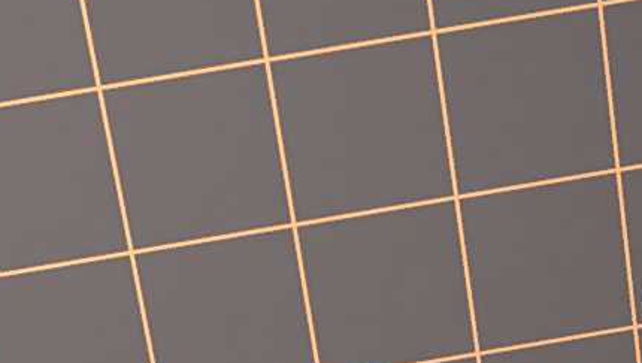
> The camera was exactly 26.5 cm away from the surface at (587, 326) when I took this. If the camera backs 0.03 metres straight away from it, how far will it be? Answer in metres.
0.295 metres
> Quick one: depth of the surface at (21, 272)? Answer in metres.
0.252 metres
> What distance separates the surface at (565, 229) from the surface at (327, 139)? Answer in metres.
0.069 metres
